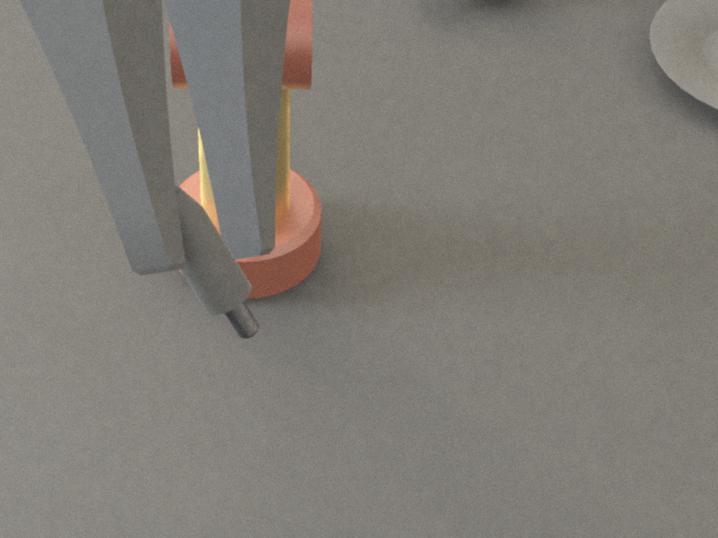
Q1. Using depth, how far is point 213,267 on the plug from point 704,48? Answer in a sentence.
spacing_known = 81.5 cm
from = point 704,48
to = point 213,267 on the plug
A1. I get 81.5 cm.

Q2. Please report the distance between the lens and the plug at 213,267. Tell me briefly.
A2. 44 cm.

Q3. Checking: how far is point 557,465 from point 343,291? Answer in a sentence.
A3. It comes to 17.3 cm.

